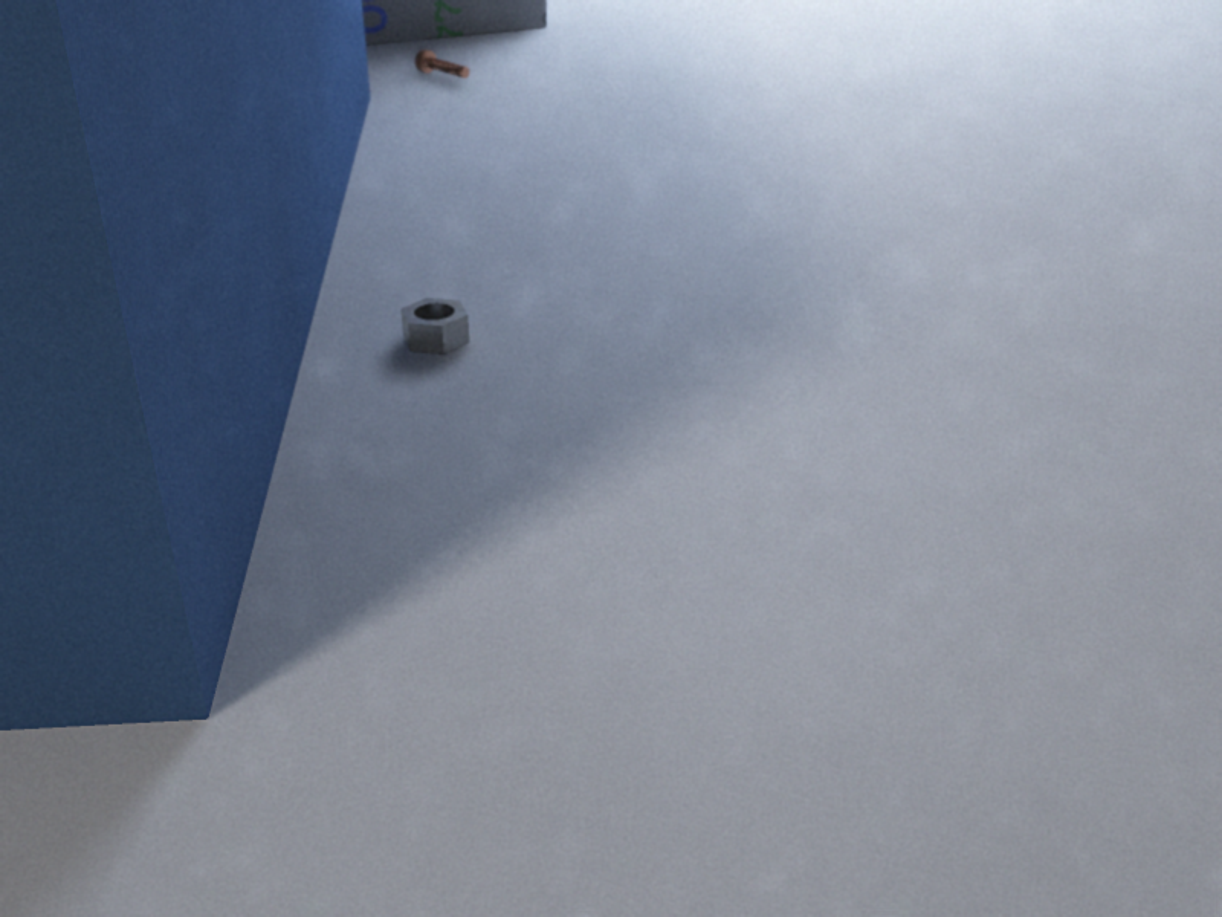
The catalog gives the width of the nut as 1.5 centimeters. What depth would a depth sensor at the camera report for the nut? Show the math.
True span = 1.5 cm (given)
Endpoints: (402, 326), (468, 326)
Apparent span = 468 - 402 = 66 px
Focal length: about 1310 px
Distance = focal length * true span / apparent span = 1310 * 1.5 / 66 = 29.8 cm
